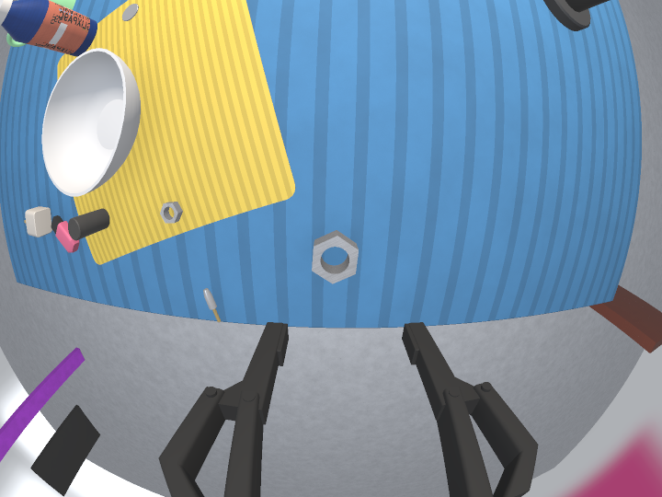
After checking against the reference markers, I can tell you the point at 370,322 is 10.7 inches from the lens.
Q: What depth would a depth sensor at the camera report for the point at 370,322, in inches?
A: 10.7
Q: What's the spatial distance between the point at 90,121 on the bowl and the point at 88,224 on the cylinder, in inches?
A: 4.7
